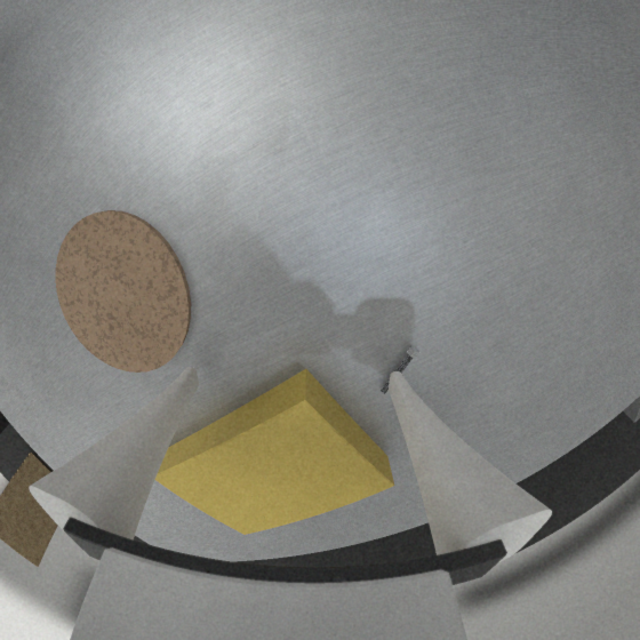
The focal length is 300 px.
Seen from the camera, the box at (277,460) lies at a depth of 16 cm.
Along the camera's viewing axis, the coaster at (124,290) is 14 cm out.
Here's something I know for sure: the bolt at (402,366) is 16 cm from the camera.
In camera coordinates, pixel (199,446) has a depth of 17 cm.
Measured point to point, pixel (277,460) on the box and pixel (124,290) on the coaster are 13 cm apart.
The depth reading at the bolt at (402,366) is 16 cm.
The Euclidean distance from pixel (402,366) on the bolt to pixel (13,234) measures 27 cm.
